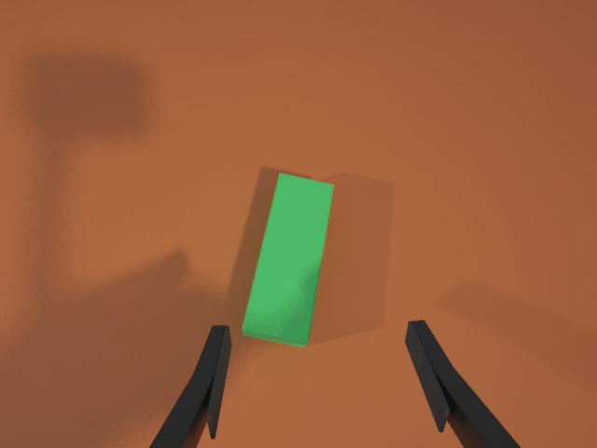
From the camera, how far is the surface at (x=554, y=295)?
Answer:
About 8.2 inches
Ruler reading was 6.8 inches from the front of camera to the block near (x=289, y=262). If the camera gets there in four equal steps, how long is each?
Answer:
1.7 inches
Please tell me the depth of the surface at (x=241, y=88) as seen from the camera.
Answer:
About 9.6 inches
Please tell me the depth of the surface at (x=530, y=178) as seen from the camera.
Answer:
About 9.5 inches
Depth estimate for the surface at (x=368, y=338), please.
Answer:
About 7.3 inches
